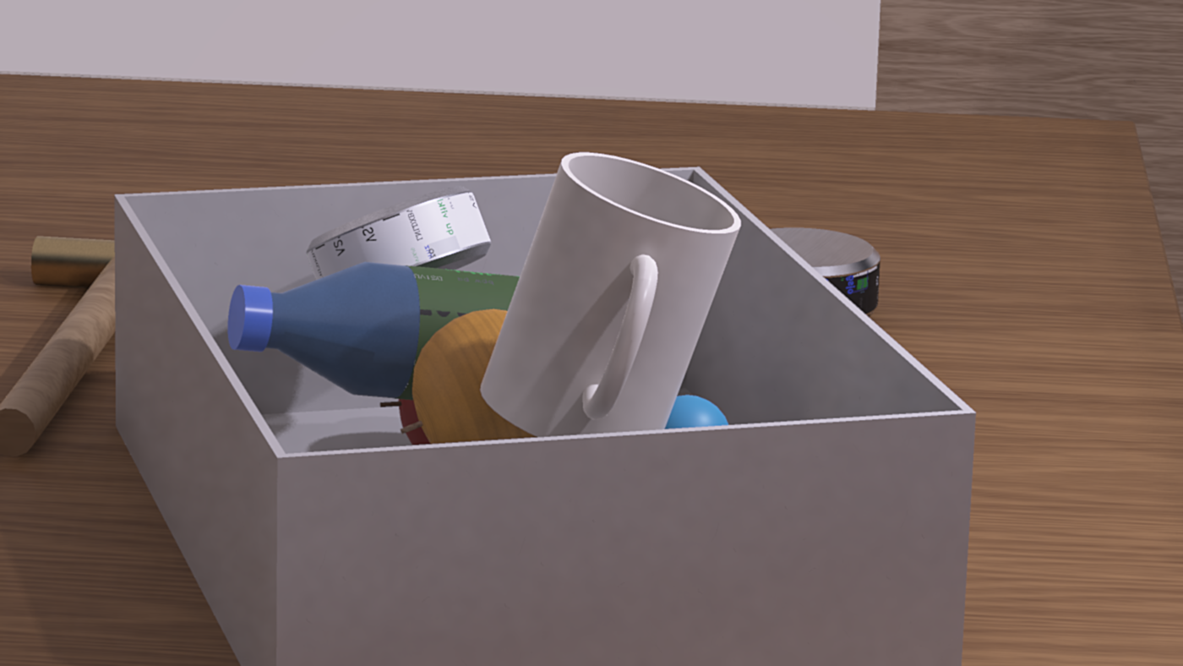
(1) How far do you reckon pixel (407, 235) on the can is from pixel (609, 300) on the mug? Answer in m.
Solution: About 0.23 m.
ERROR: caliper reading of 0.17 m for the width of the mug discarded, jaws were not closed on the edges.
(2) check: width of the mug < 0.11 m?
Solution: Yes.
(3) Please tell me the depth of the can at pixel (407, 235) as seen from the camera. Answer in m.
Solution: 1.99 m.
